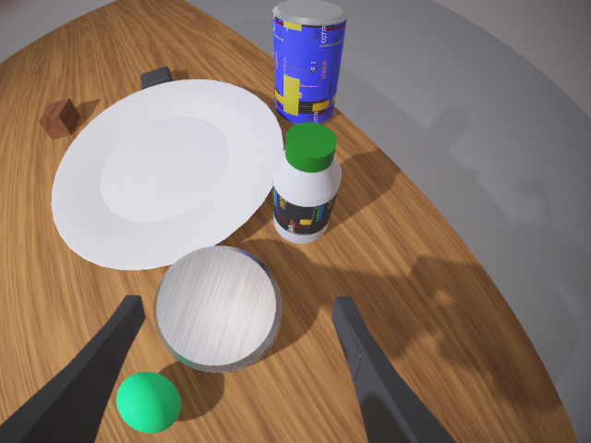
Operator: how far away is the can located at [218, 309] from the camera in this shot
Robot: 17 centimeters.
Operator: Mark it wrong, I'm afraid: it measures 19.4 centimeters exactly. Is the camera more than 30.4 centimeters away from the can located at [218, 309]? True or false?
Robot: False.
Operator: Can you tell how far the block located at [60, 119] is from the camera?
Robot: 30.2 centimeters.
